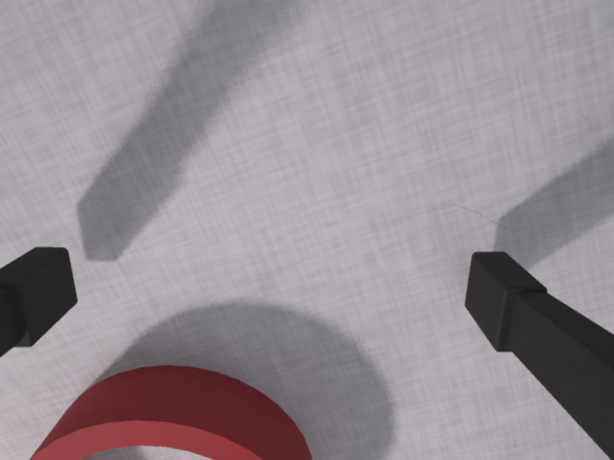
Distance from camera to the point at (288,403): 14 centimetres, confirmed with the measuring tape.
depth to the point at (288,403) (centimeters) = 14
